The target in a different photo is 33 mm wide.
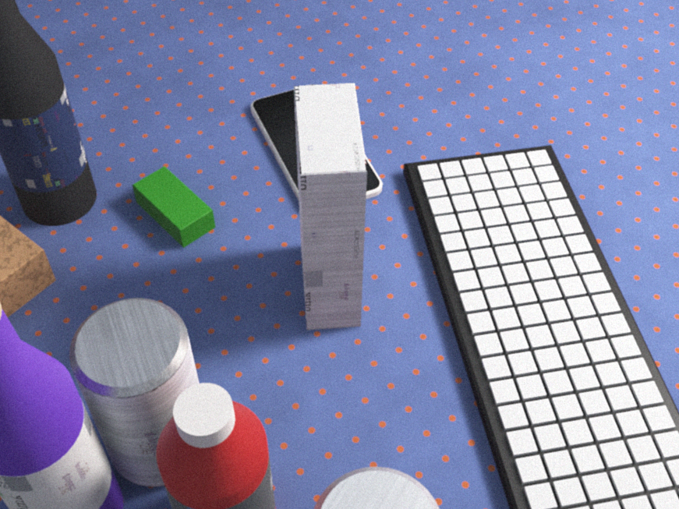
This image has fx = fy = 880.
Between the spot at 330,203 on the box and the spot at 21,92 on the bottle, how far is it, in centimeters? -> 23.5 cm
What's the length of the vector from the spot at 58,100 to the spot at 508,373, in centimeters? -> 37.2 cm
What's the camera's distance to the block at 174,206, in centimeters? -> 69.3 cm
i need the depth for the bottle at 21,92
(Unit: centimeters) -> 60.3 cm
